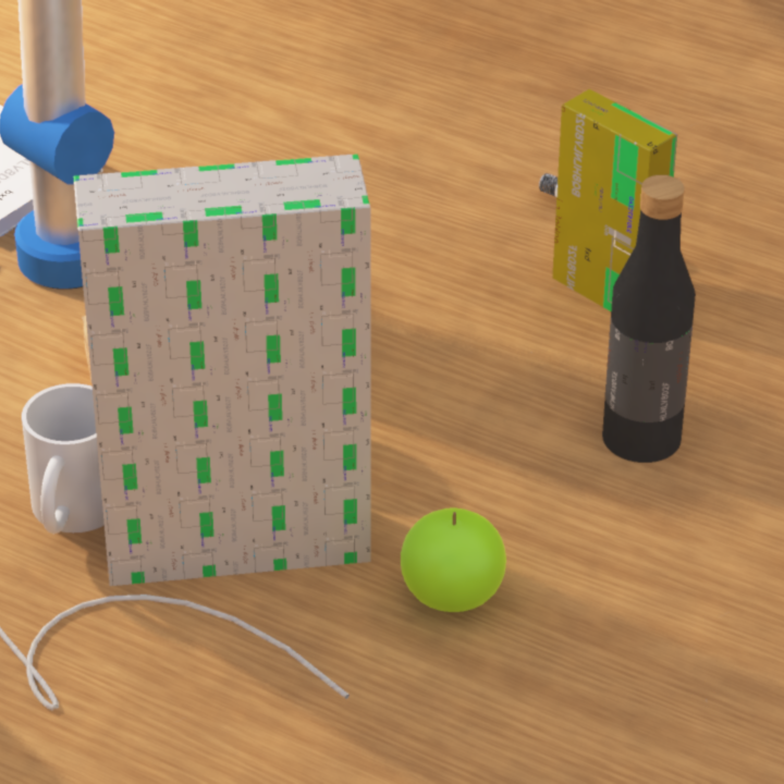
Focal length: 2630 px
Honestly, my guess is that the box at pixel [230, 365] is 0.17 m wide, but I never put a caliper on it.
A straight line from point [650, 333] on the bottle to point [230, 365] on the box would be 0.33 m long.
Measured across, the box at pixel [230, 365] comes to 0.19 m.
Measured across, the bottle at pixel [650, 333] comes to 0.06 m.
